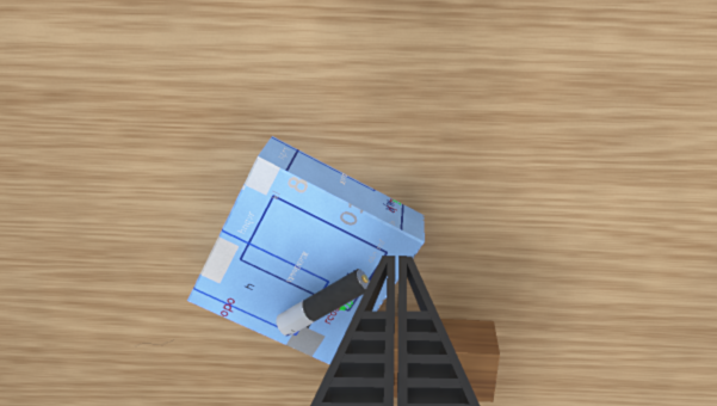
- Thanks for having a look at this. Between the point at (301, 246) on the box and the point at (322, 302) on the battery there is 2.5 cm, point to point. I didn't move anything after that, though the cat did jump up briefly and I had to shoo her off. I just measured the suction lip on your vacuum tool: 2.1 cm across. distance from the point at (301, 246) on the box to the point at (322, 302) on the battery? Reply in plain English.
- You said it's 2.5 cm.
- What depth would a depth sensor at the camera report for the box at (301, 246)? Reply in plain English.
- Depth: 23.2 cm.
